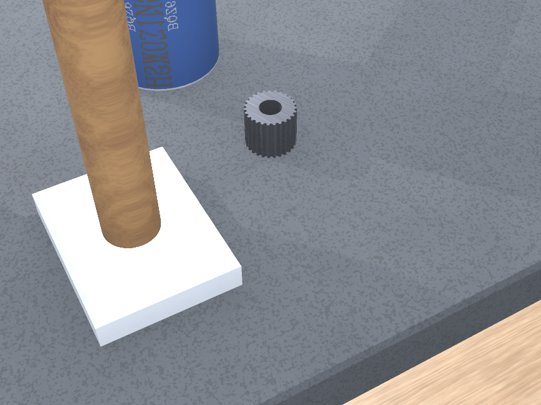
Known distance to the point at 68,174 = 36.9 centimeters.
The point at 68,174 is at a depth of 36.9 centimeters.
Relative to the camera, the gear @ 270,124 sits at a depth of 36.1 centimeters.
